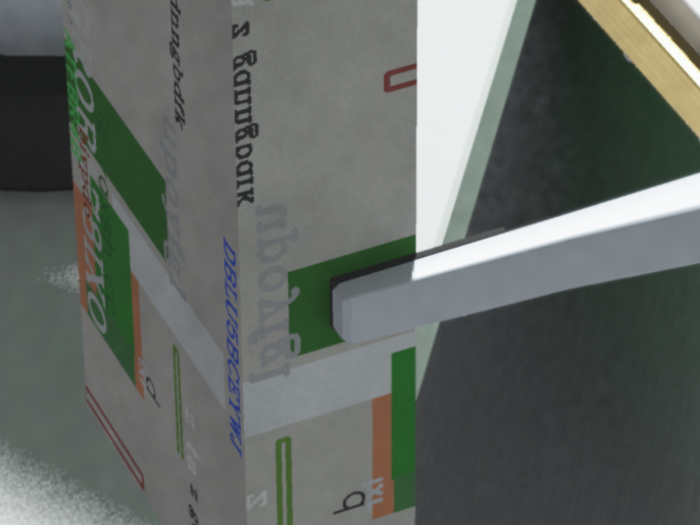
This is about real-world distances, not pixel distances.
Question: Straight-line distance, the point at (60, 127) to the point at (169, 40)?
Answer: roughly 49 cm

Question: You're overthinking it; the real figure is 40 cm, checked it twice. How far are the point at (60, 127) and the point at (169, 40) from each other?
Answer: 40 cm

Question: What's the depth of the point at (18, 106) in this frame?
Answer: roughly 103 cm

